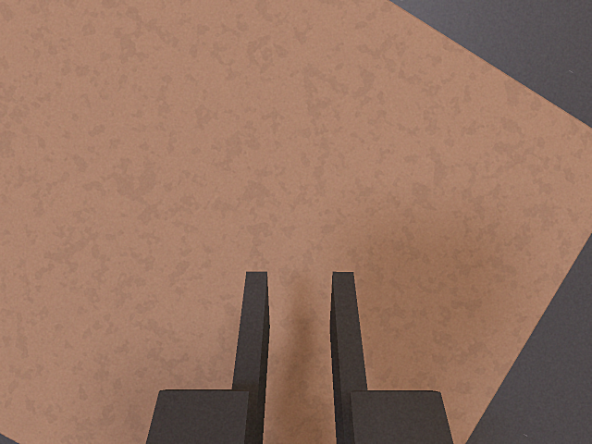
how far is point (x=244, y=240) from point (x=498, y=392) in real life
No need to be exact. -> 14 cm
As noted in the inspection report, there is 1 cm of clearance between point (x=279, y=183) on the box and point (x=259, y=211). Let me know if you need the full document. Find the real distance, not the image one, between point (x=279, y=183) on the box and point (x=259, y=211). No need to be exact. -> 1 cm
